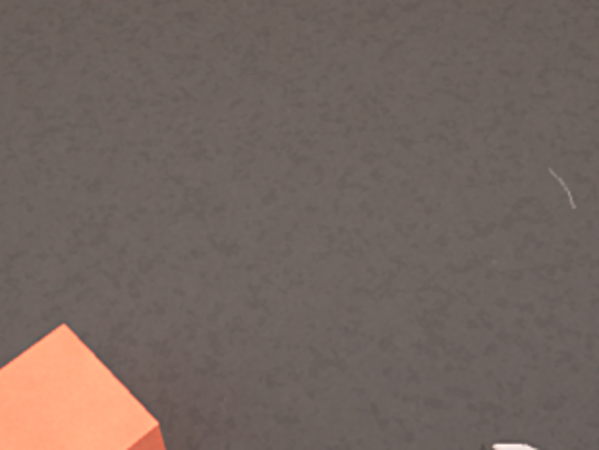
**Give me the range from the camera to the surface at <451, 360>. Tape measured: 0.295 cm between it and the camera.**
Roughly 0.295 m. The 0.295 cm figure must have the wrong number or unit.

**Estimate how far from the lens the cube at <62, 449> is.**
0.211 m

